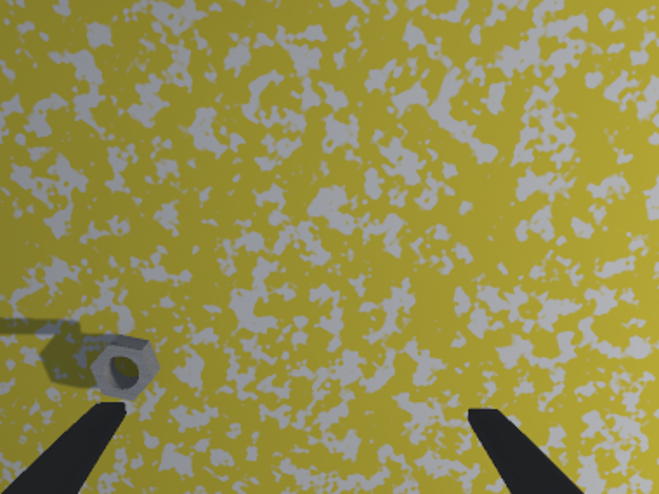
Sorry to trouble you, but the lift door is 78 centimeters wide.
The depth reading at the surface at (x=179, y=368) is 17.5 centimeters.
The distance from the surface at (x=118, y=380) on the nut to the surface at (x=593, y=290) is 17 centimeters.
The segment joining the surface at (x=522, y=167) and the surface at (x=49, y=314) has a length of 17.2 centimeters.
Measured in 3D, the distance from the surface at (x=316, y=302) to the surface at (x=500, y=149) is 8 centimeters.
